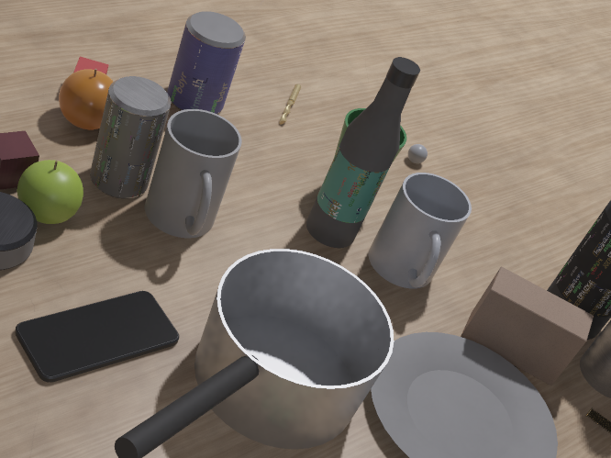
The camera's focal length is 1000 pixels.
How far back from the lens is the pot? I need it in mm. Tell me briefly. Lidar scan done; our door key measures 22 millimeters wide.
1016 millimeters from the camera.
